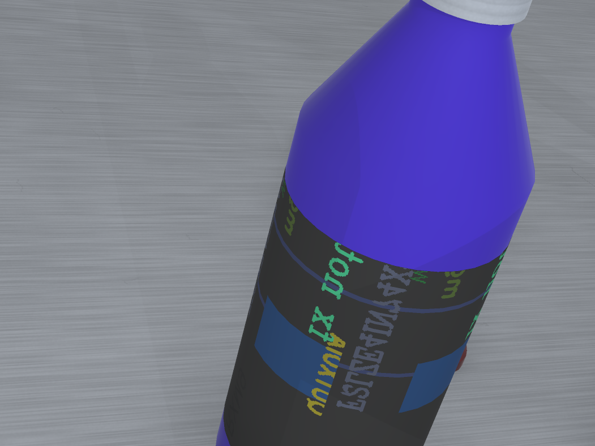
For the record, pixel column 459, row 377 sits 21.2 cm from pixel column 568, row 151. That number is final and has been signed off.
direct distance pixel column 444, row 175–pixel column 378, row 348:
5.4 cm
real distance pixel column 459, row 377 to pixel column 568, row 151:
21.2 cm
